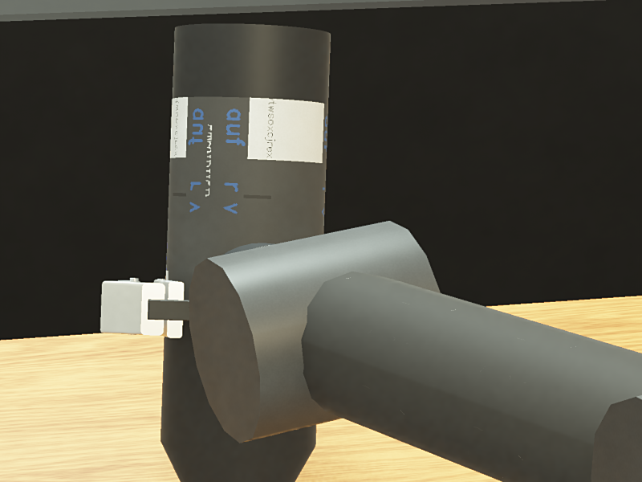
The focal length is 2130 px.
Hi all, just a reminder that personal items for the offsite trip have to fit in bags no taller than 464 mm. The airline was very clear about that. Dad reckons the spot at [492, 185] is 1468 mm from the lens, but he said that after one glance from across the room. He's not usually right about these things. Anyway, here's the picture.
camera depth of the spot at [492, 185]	2018 mm
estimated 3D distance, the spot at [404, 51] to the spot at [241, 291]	998 mm
